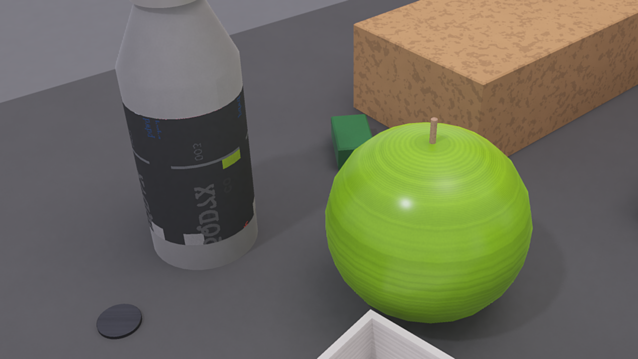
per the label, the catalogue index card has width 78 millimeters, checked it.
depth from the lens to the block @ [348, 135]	390 millimeters
